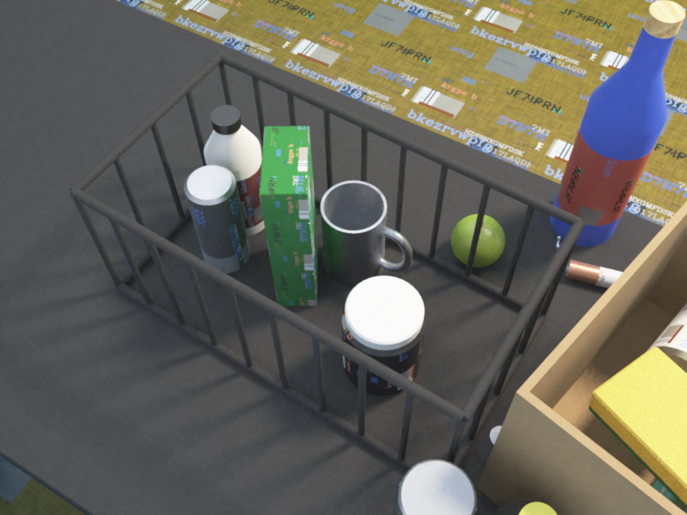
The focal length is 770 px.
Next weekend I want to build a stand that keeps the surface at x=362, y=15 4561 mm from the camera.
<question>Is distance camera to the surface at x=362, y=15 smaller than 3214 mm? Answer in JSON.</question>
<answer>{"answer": true}</answer>
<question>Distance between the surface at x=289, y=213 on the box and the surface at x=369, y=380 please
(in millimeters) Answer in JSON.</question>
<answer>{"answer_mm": 186}</answer>
